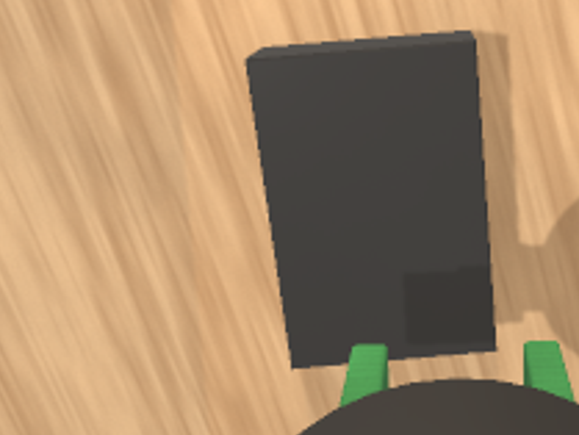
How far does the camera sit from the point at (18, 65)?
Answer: 232 mm
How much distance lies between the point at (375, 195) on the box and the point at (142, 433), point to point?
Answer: 135 mm
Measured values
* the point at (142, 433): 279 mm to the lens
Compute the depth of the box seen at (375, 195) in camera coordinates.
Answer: 203 mm
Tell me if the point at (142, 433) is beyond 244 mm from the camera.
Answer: Yes
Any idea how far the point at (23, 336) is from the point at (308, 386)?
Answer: 100 mm
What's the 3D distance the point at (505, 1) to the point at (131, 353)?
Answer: 177 mm
